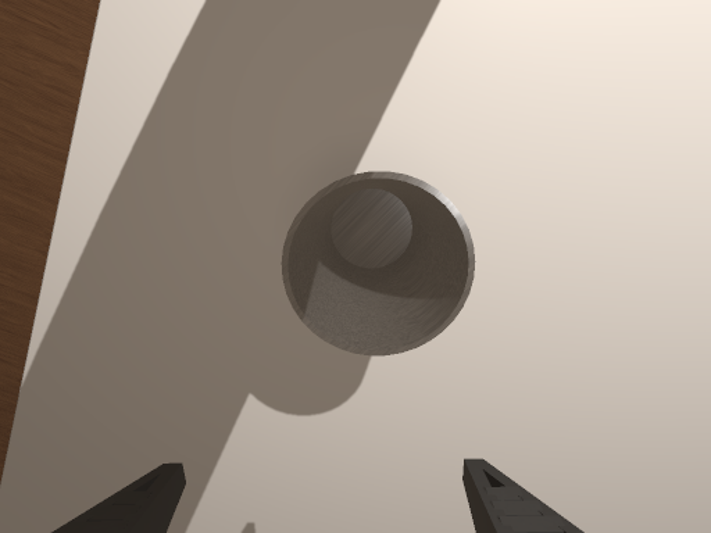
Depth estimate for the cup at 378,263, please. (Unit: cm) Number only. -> 27.5
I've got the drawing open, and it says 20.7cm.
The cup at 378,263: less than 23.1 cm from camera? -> Yes
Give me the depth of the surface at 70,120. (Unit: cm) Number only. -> 84.1
